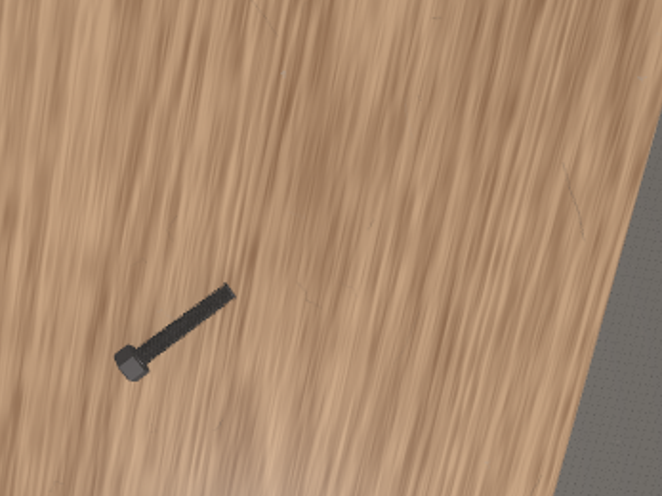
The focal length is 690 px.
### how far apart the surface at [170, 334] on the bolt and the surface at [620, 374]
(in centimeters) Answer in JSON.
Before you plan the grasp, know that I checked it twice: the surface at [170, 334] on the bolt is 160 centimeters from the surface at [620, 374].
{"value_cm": 160}

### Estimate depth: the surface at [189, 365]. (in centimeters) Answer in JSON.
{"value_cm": 27.4}

